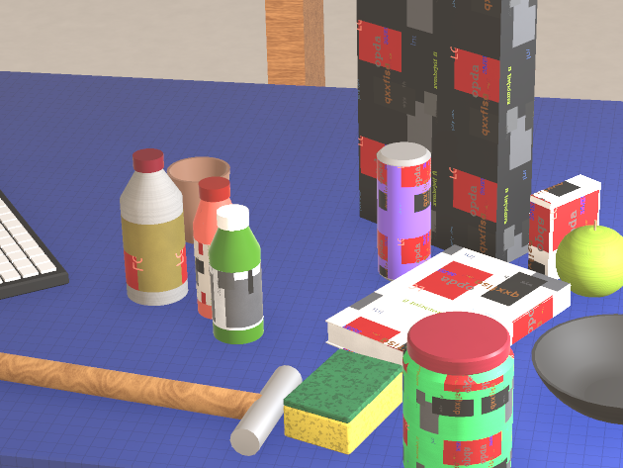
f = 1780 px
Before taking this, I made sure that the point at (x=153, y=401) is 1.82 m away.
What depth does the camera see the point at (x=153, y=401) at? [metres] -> 1.82 m
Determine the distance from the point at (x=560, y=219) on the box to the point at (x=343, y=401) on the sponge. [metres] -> ~0.42 m
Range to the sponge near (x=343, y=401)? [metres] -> ~1.75 m
